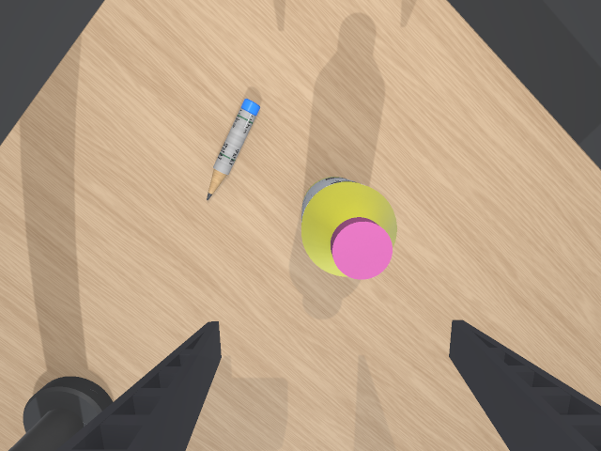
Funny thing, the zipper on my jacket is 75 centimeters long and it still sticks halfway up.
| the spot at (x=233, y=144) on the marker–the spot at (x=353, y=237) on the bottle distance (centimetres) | 17.6 |
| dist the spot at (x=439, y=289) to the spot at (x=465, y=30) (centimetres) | 24.3 |
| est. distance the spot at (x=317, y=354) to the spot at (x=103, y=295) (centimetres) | 23.3 |
